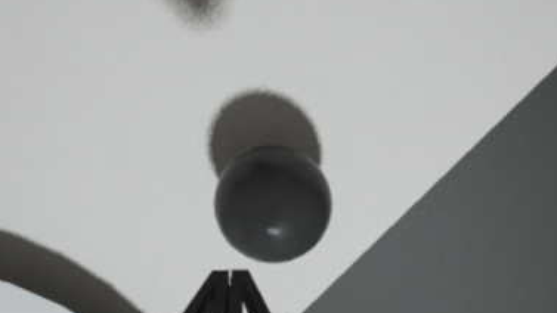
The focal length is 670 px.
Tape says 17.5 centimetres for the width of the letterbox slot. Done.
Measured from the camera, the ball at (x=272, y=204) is 22.1 centimetres away.
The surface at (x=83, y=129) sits 25.7 centimetres from the camera.
